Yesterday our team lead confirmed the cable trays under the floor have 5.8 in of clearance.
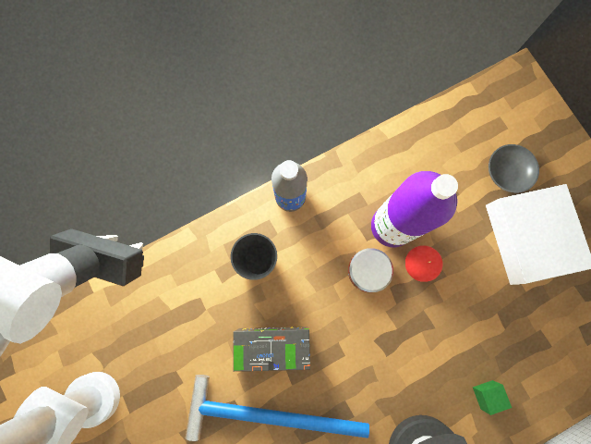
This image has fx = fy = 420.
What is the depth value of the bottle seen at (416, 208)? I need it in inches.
About 23.5 in.
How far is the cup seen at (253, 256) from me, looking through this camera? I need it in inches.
Around 33 in.
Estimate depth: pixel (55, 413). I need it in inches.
24.5 in or so.
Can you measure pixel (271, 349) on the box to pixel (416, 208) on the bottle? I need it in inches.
My estimate is 13.8 in.
